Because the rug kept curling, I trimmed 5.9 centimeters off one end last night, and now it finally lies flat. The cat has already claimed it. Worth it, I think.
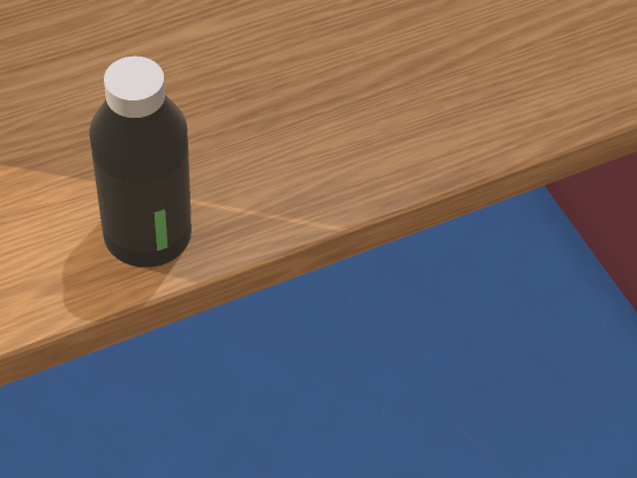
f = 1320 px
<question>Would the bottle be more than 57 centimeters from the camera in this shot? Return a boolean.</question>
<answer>true</answer>
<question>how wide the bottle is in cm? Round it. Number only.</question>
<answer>5</answer>
